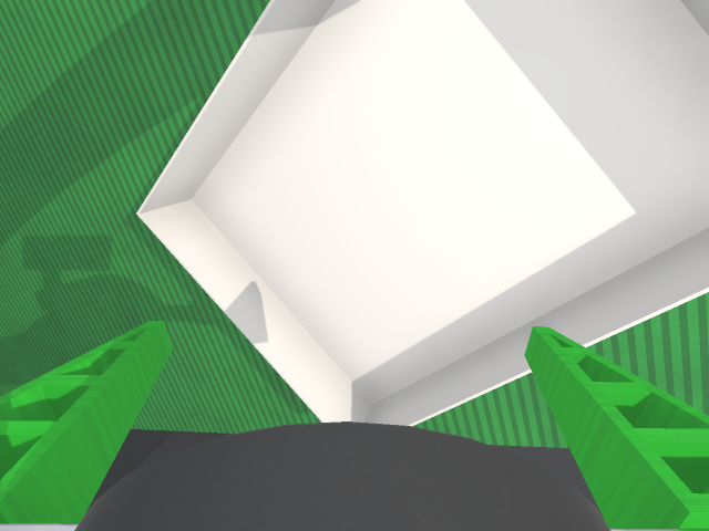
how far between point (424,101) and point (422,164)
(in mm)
38 mm.
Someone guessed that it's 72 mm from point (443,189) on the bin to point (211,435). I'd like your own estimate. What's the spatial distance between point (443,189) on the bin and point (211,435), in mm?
1525 mm.
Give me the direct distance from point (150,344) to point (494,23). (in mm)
230 mm.
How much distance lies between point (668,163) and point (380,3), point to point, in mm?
184 mm.
